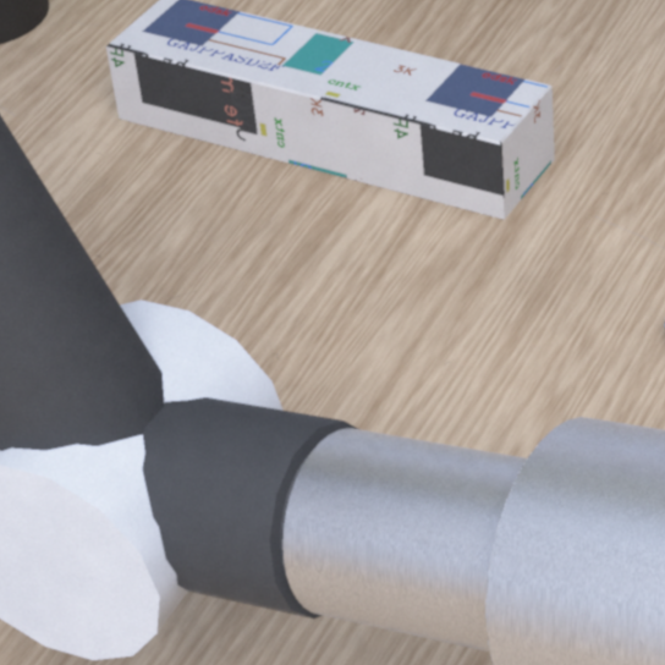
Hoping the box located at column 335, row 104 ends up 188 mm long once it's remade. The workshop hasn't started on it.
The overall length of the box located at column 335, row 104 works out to 184 mm.
